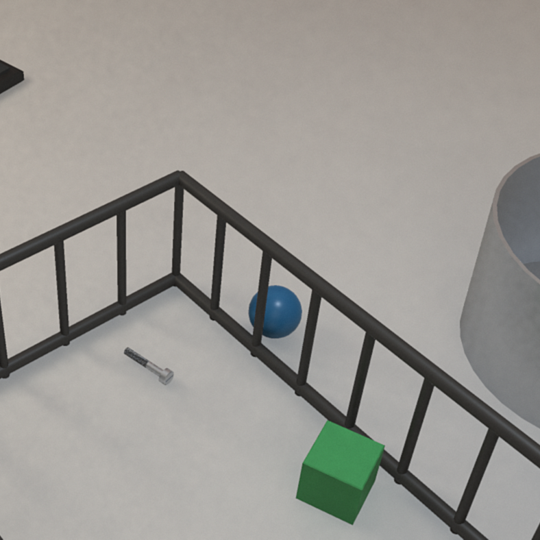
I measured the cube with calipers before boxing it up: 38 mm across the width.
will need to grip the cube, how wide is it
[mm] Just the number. 38
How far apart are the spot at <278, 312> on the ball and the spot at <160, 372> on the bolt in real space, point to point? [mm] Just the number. 85
